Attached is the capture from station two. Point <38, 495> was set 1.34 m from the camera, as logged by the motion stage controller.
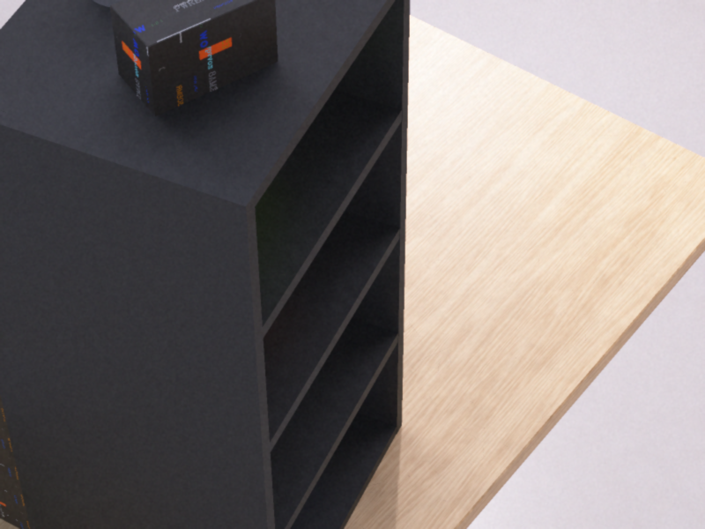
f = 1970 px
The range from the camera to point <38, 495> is 1.34 m.
